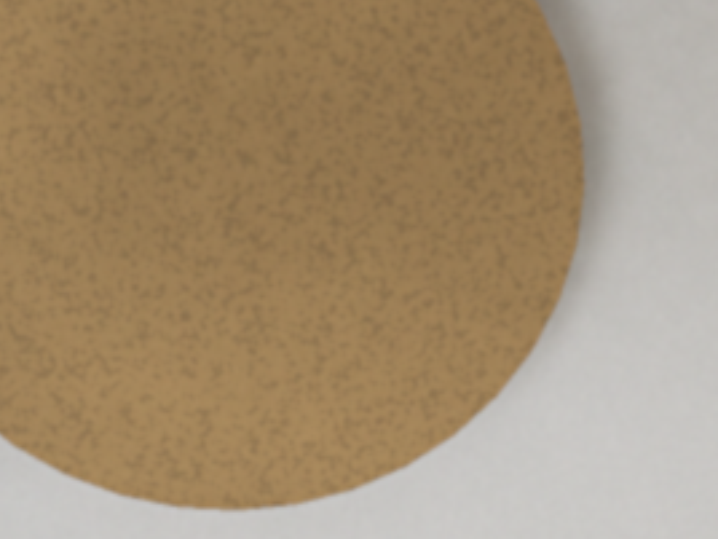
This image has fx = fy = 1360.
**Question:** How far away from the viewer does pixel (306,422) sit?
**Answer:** ~7 inches

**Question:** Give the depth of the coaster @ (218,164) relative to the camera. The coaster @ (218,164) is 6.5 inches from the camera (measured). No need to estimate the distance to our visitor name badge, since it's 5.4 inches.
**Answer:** 6.5 inches

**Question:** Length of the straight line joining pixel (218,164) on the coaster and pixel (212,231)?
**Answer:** ~0.3 inches

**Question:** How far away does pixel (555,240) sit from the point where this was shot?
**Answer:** ~6.7 inches

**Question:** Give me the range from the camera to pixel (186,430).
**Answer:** ~7 inches

